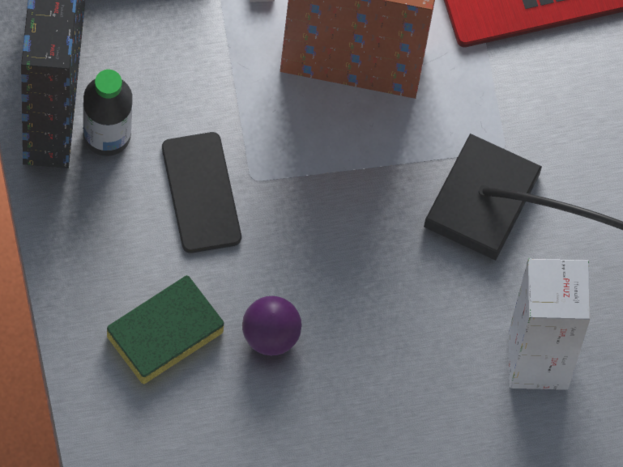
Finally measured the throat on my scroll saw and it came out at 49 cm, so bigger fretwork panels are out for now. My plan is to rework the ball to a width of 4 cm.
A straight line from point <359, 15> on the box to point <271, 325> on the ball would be 36 cm long.
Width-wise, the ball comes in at 6 cm.
